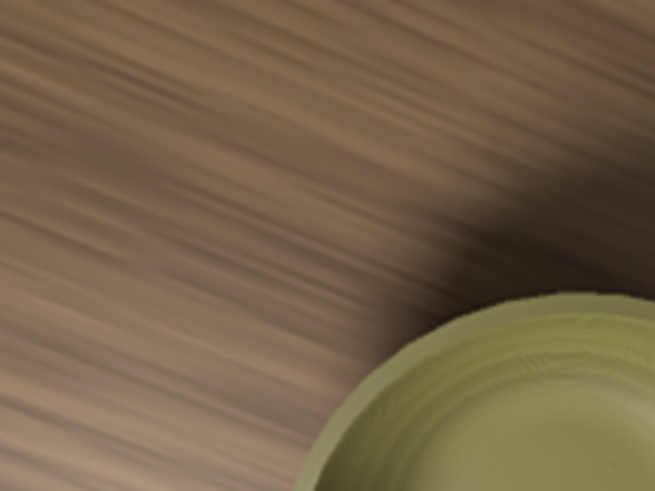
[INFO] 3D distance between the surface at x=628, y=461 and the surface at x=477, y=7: 3.2 in.
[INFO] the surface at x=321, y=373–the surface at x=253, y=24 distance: 2.4 in.
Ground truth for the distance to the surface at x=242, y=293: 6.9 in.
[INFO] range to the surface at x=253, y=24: 6.6 in.
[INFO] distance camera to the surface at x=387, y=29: 6.5 in.
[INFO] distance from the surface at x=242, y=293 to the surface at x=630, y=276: 2.7 in.
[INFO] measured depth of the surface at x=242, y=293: 6.9 in.
